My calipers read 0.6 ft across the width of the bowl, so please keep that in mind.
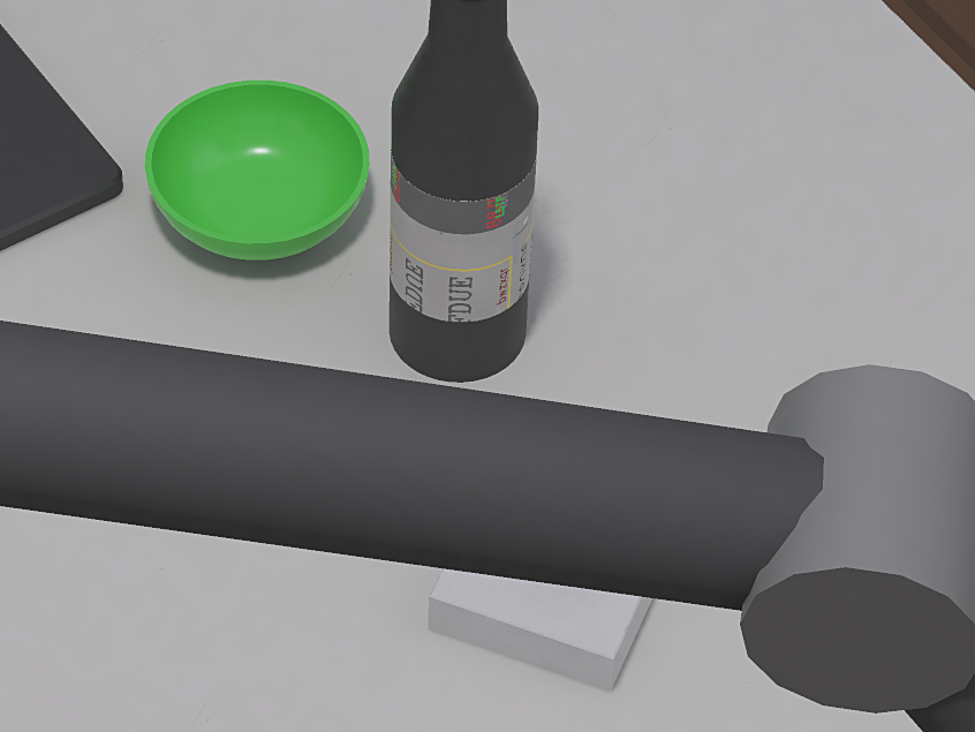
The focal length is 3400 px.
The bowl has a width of 0.6 ft.
